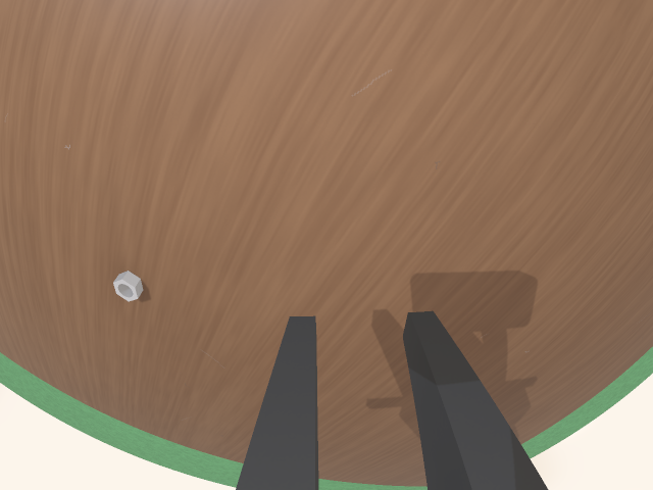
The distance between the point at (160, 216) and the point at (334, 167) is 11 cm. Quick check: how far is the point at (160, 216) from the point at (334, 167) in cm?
11 cm
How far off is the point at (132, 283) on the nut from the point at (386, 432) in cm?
32.4 cm
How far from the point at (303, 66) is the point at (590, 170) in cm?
18.7 cm
